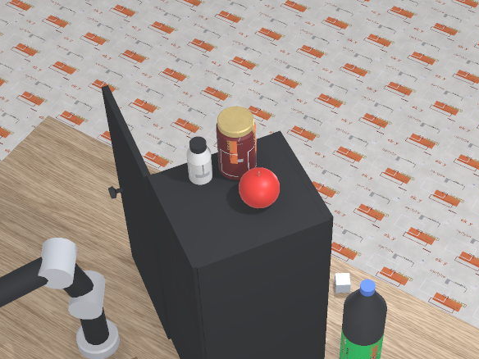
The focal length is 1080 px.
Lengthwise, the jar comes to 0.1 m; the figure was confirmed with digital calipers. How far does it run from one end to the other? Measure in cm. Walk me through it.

Physical size = 10.0 cm, as given
Answer: 10.0 cm
